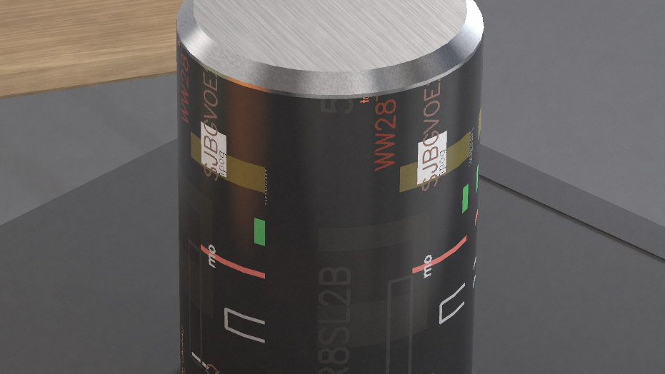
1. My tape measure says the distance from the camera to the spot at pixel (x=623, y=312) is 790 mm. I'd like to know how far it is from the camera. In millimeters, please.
790 mm.
